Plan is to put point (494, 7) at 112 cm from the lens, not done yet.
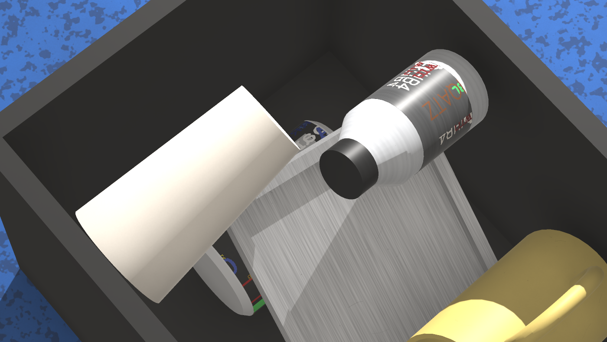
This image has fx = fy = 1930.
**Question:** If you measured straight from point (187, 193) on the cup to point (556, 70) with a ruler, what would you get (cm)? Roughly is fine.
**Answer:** 37 cm

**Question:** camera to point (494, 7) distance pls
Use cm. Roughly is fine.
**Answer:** 129 cm

